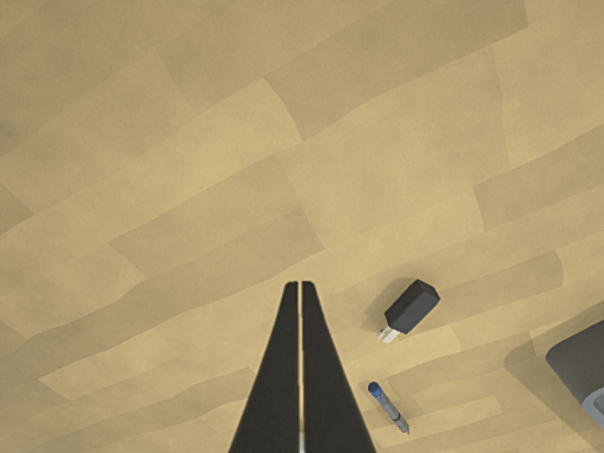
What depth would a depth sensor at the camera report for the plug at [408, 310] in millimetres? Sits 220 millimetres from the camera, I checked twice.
220 millimetres

